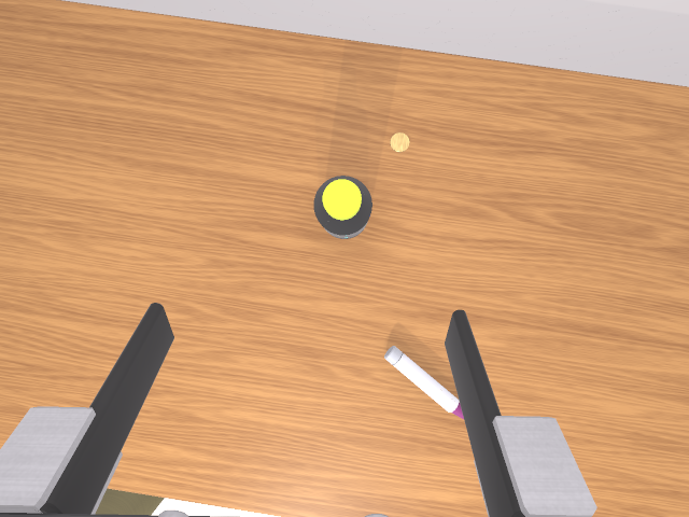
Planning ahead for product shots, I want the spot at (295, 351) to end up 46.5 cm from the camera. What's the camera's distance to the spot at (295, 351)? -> Its depth is about 40 cm.
